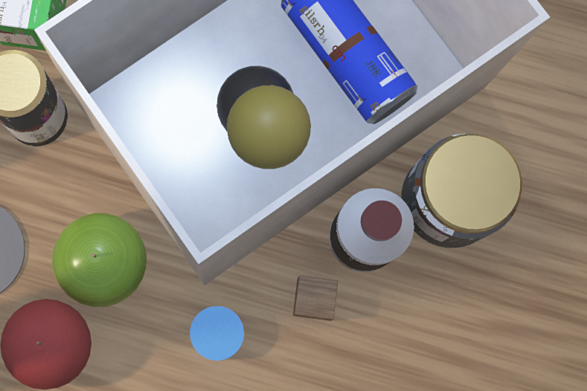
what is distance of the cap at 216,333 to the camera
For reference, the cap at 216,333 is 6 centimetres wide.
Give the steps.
Real size ≈ 6.0 cm (from the question)
Opposite edges: (190, 333), (243, 333)
Apparent size = 243 - 190 = 53 px
Focal length ≈ 1210 px
Distance = focal length * real size / apparent size = 1210 * 6.0 / 53 = 137.0 cm
